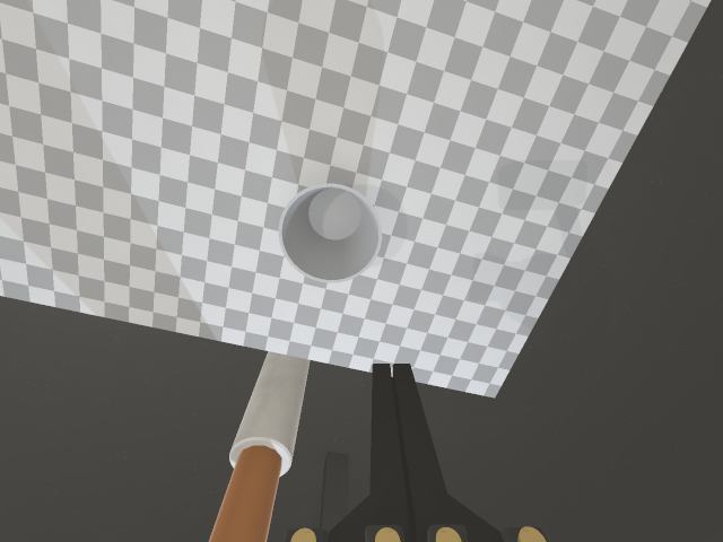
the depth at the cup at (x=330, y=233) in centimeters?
approximately 37.8 cm

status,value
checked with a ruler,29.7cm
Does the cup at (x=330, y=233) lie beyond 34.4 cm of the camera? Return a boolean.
false

